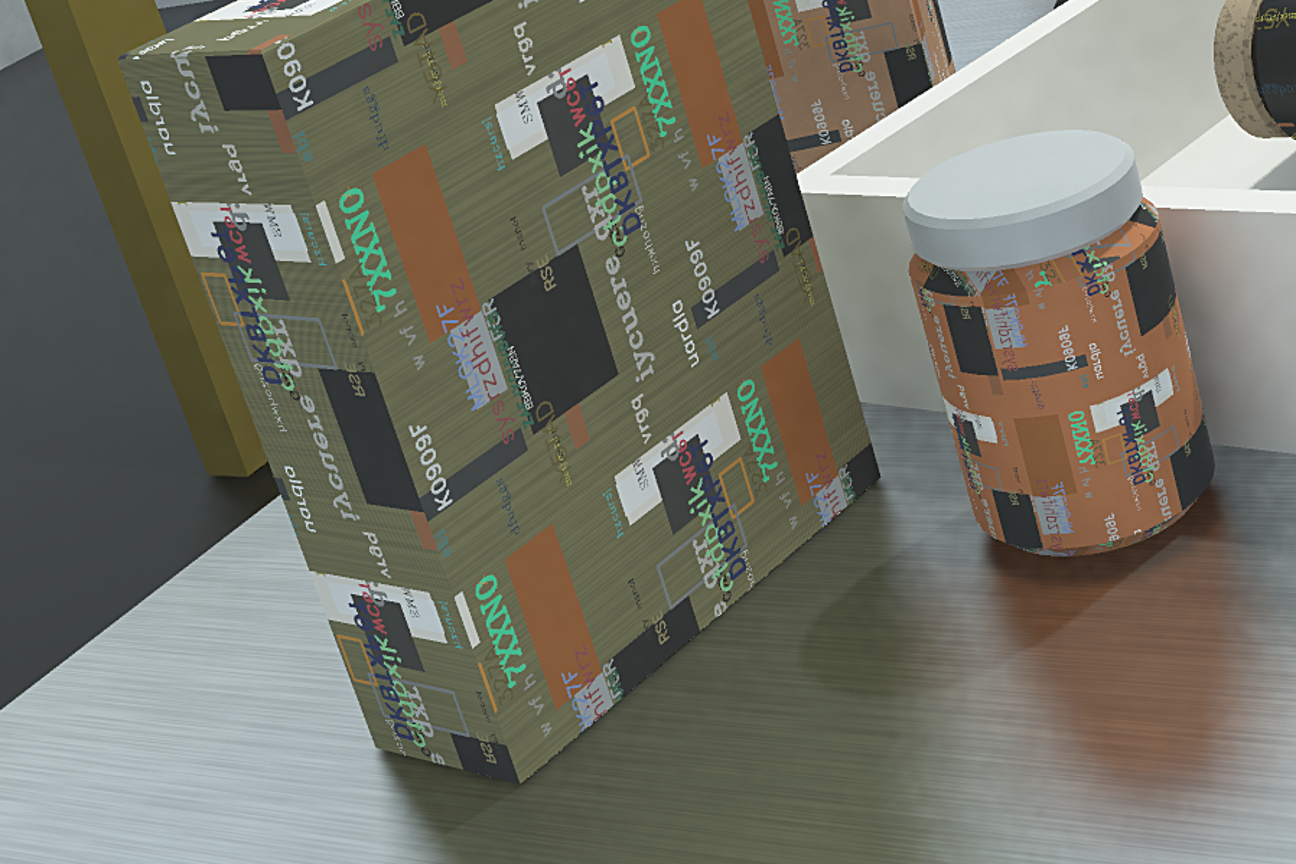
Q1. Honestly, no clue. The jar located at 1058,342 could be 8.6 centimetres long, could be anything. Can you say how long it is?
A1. About 11.6 centimetres.

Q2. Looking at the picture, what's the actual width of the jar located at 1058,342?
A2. About 6.7 centimetres.

